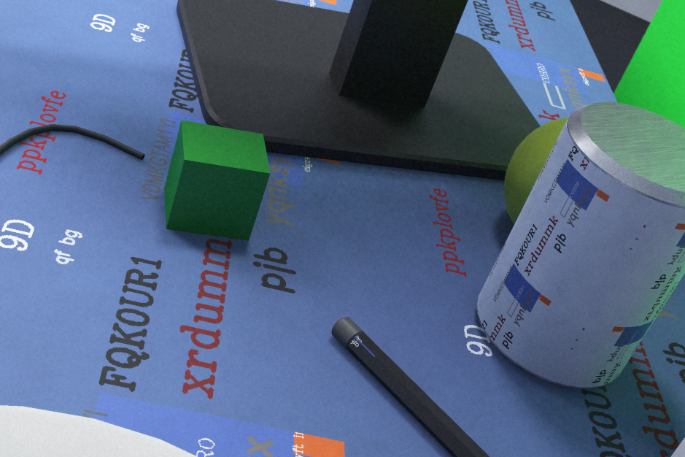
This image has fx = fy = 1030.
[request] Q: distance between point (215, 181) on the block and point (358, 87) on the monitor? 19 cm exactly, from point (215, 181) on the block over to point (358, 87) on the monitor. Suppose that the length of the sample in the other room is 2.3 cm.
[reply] 19 cm
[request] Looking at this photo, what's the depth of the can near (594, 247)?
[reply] Approximately 47.5 cm
